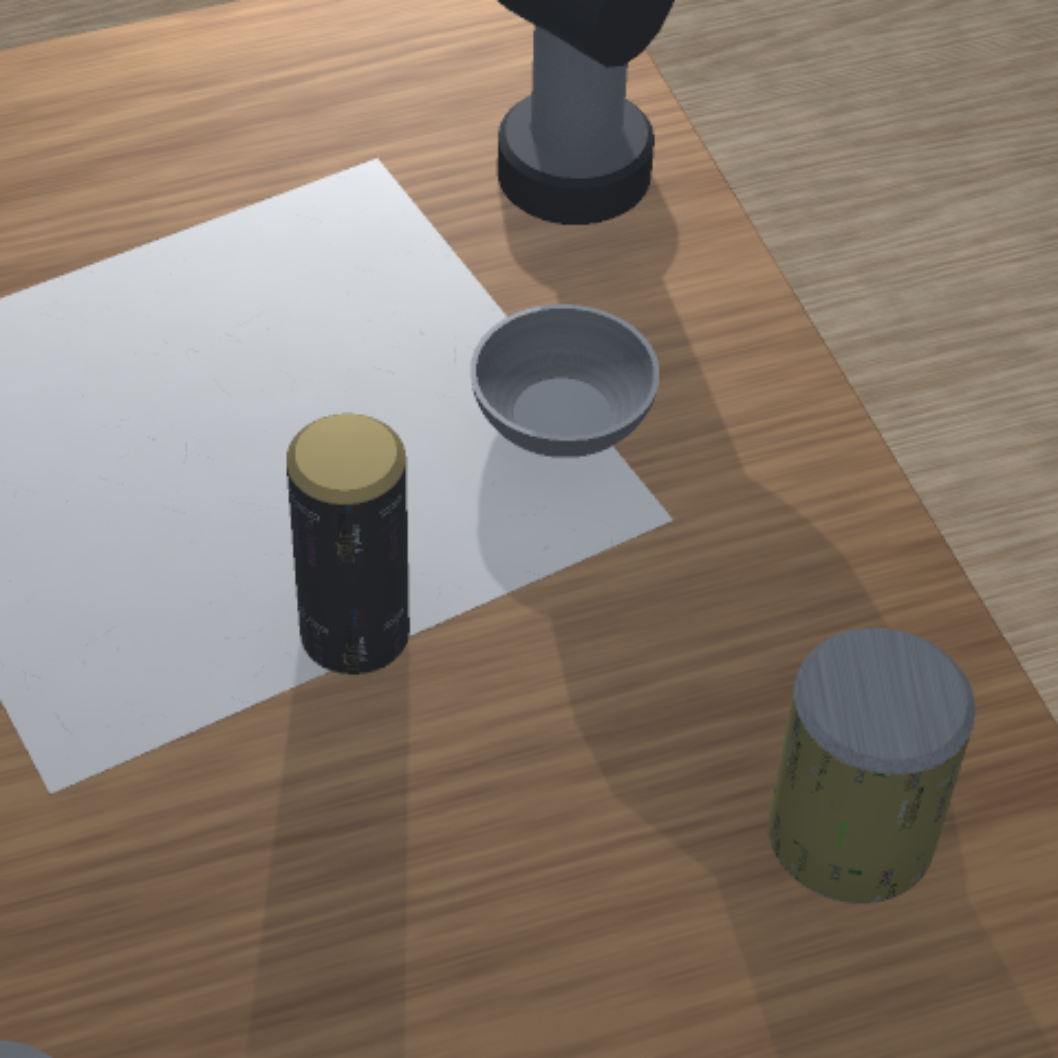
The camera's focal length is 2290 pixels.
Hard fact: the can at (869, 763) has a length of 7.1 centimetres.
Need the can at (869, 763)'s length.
7.1 centimetres.

